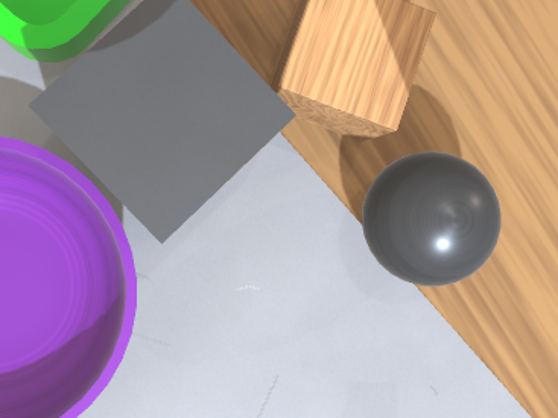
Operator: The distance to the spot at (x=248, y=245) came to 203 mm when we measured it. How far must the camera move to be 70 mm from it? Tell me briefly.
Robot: That comes to 133 mm.
